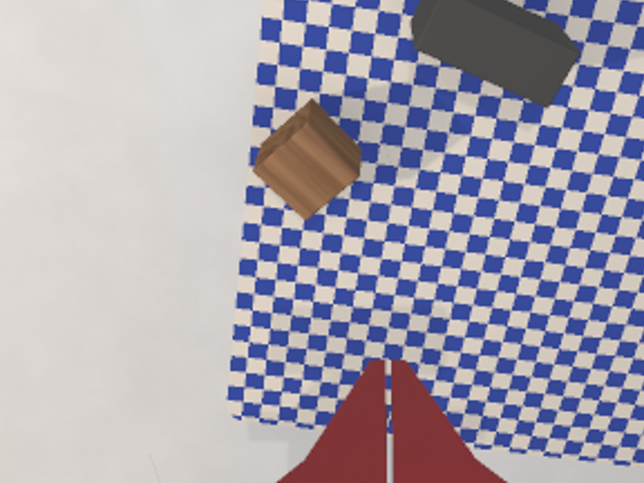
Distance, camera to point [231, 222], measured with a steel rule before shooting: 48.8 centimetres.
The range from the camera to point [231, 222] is 48.8 centimetres.
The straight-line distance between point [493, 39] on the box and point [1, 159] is 28.7 centimetres.
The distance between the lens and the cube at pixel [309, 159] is 42 centimetres.
